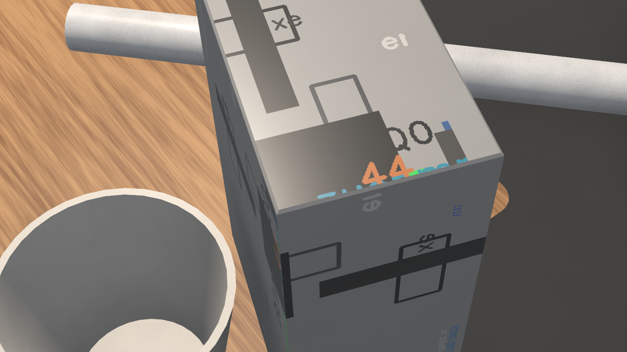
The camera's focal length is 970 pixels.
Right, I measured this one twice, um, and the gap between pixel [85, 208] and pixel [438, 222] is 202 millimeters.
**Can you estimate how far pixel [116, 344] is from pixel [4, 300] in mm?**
98 millimeters

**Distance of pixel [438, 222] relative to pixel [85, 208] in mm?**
202 millimeters

